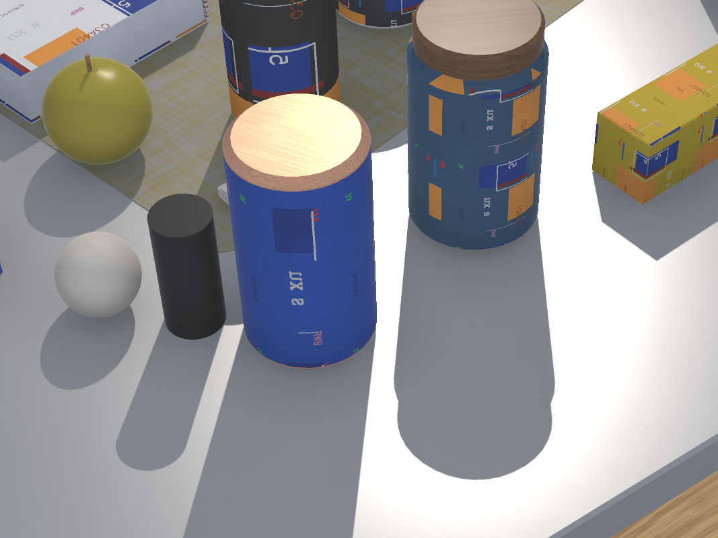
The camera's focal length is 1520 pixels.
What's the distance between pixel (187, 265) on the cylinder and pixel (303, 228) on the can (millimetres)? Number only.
77

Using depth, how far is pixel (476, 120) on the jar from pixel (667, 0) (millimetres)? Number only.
280

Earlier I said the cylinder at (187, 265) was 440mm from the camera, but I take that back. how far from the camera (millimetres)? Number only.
715

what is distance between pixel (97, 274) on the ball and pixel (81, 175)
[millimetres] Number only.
125

